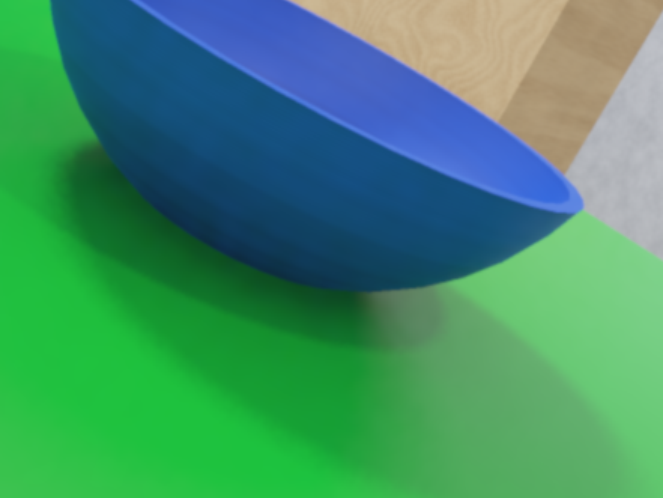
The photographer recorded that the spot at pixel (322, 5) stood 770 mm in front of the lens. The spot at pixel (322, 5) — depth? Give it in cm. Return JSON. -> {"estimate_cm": 77}
